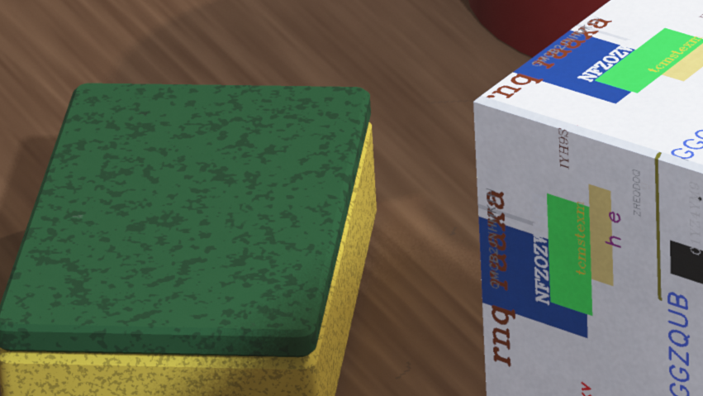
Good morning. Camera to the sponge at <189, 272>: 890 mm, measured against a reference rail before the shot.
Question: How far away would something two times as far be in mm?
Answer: That would be 1780 mm.

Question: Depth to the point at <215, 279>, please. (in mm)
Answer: The point at <215, 279> sits 888 mm from the camera.

